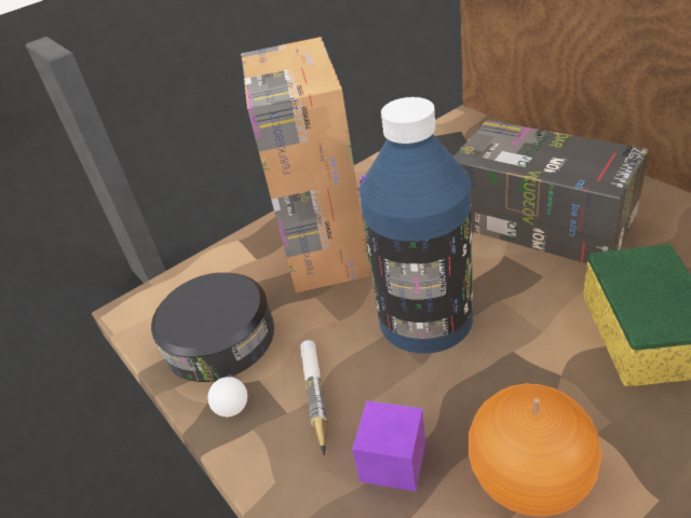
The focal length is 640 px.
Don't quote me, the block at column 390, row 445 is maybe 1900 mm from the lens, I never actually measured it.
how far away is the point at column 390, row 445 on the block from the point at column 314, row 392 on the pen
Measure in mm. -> about 81 mm
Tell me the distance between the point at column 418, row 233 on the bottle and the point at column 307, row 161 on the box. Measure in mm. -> about 106 mm
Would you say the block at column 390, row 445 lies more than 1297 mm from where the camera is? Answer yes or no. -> no
